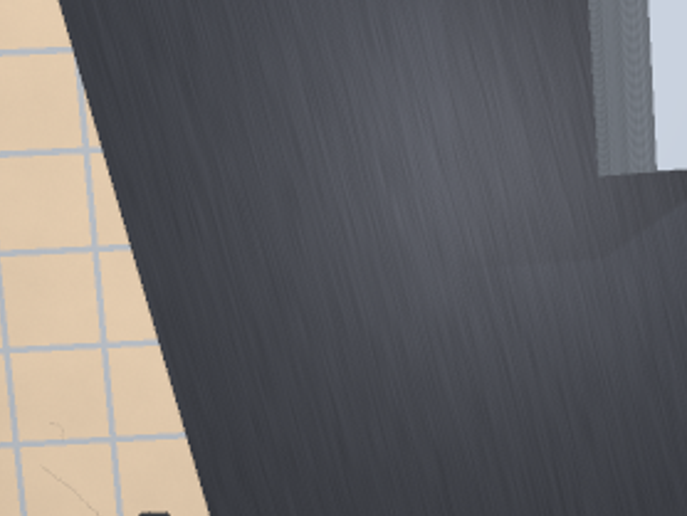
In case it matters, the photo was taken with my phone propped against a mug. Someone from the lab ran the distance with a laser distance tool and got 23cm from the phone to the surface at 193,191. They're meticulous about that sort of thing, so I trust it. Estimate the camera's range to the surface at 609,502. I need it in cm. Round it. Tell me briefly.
The surface at 609,502 has a depth from the camera of 22cm.
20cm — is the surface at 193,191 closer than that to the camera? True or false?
false
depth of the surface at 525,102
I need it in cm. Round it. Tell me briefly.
The camera is separated from the surface at 525,102 by 21cm.
